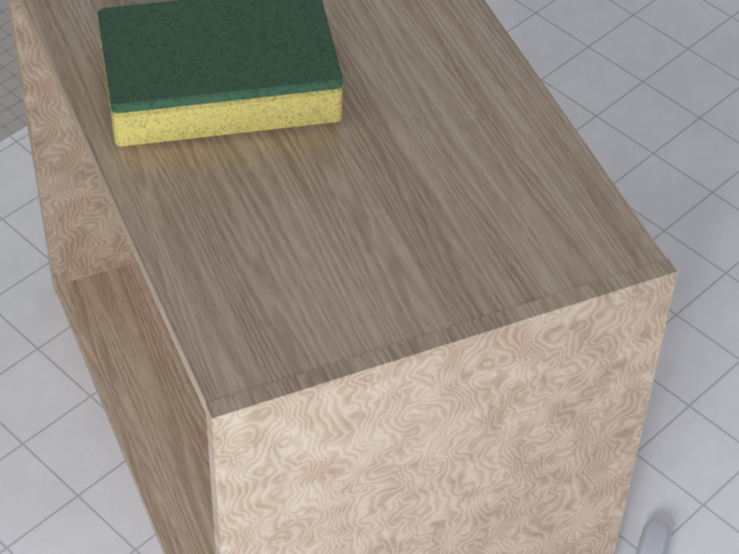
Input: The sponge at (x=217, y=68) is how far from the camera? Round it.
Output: ~35 inches
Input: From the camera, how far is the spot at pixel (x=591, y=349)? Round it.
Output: ~34 inches
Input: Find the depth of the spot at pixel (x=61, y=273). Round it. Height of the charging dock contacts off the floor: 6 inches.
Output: ~47 inches
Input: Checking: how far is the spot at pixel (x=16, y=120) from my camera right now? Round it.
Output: ~93 inches
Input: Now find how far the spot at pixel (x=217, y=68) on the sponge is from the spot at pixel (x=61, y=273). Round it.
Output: ~13 inches
